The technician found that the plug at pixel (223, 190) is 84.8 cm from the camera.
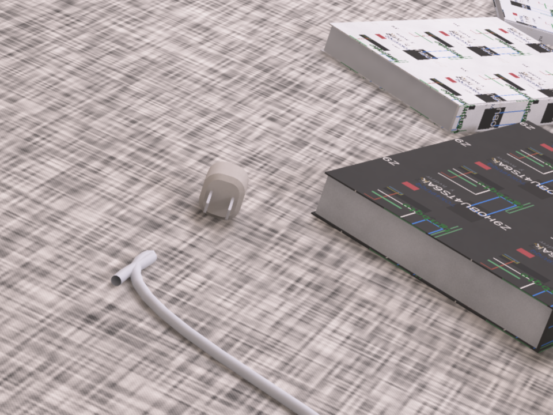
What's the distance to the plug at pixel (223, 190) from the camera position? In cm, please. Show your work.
Distance from the camera ≈ 84.8 cm (as stated)
So the depth is 84.8 cm.
